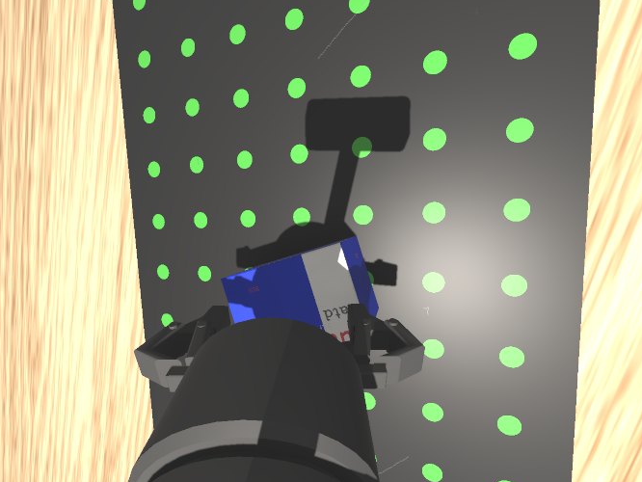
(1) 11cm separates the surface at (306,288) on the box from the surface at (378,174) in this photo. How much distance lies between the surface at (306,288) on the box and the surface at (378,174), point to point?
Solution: 11cm.
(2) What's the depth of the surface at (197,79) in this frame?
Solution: ~26.7cm.
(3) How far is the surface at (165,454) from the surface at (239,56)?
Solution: ~28.8cm.
